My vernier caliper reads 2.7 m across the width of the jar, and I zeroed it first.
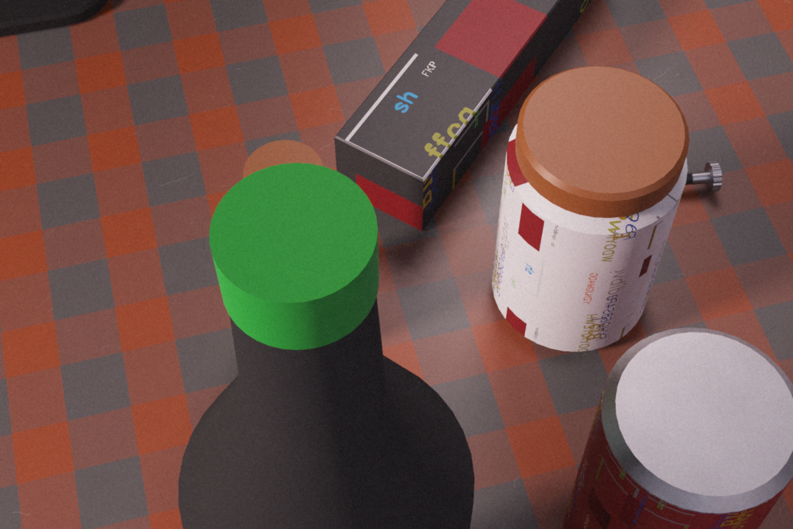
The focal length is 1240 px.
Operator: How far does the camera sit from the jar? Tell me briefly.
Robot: Close to 17.9 inches.
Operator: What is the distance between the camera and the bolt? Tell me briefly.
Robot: The bolt sits about 23.1 inches away.
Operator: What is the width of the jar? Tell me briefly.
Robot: 2.7 m can't be right. It looks like about 2.7 inches.
